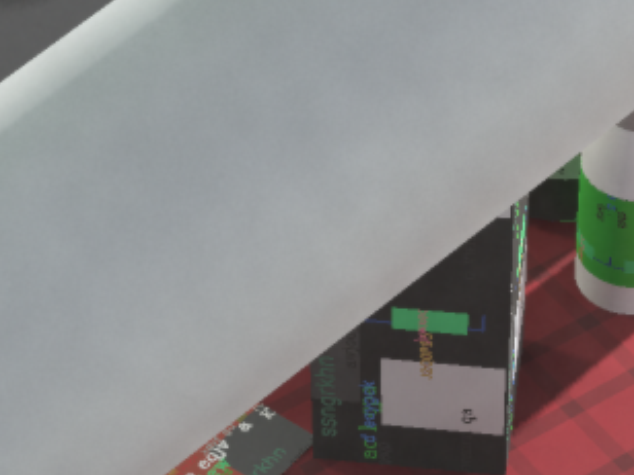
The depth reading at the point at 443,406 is 1102 mm.
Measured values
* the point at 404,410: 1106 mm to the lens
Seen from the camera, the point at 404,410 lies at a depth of 1106 mm.
